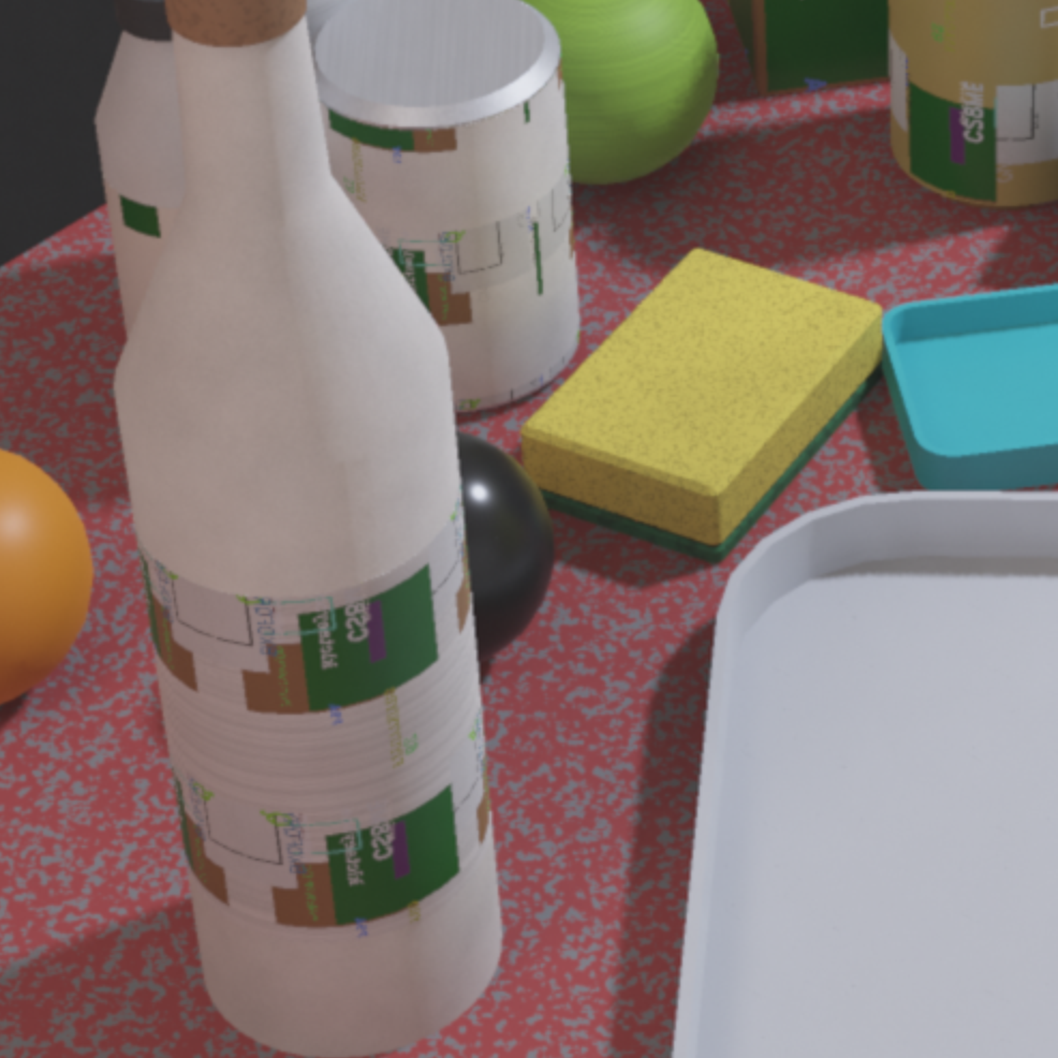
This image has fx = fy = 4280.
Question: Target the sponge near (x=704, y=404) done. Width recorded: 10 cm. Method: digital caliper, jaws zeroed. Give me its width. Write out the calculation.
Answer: Real size = 10.0 cm, as given
Answer: 10.0 cm
